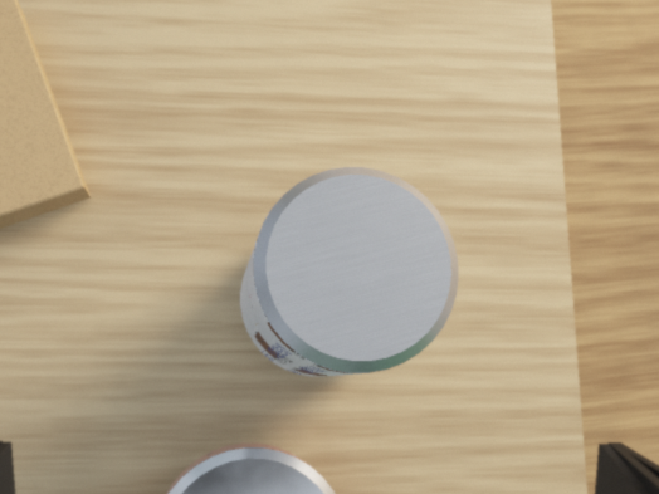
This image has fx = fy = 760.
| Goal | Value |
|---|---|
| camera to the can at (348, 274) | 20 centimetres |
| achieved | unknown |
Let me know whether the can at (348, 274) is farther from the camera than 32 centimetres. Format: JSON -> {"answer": false}
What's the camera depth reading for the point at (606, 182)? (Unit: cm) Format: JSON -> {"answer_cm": 41}
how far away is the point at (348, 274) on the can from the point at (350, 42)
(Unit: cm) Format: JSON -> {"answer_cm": 18}
